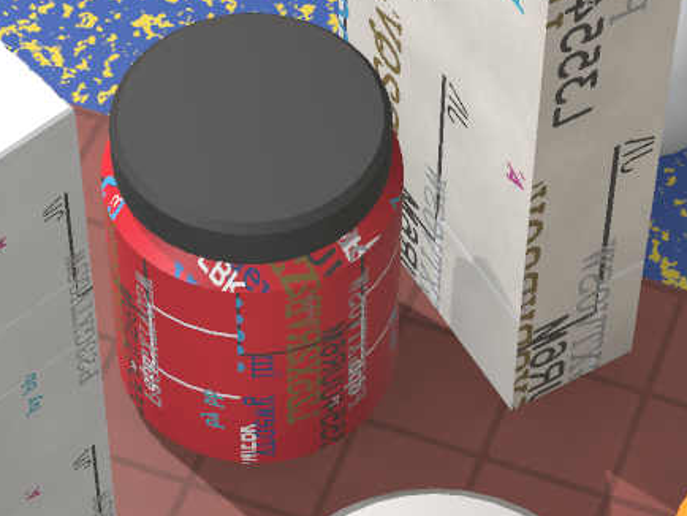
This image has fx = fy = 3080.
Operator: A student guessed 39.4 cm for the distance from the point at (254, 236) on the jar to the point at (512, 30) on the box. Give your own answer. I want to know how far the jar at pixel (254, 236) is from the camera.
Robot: 67.5 cm.
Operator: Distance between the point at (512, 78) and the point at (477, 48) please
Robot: 1.5 cm.
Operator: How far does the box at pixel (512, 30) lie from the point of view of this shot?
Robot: 65.9 cm.
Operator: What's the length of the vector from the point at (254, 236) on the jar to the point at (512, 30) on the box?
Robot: 7.3 cm.
